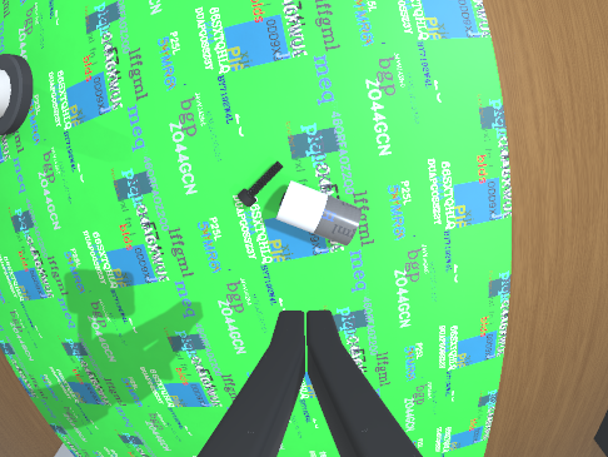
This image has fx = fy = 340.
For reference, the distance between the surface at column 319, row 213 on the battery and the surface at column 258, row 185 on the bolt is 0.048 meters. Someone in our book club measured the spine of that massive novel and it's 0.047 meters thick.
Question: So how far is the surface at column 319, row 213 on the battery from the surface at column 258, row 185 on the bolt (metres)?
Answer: 0.048 meters.

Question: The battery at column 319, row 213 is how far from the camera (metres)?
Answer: Approx. 0.217 meters.

